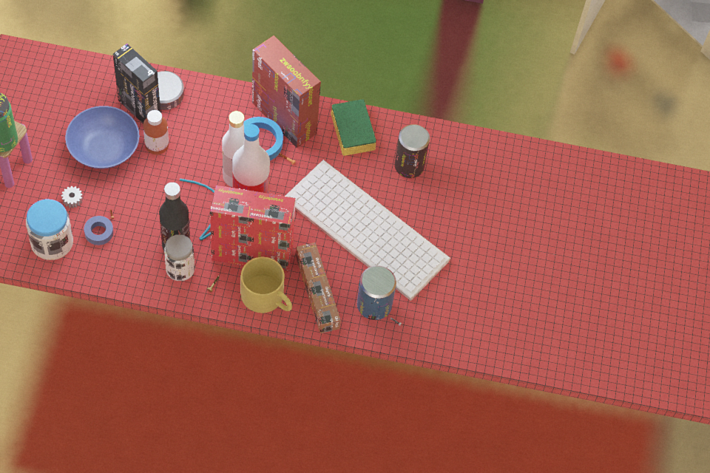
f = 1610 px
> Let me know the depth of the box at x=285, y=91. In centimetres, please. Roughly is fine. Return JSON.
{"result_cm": 338}
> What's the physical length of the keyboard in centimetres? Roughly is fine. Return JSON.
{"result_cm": 36}
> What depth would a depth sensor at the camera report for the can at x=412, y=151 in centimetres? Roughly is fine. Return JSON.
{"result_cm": 340}
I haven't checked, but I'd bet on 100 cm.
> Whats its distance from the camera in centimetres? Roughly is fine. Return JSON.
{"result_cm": 340}
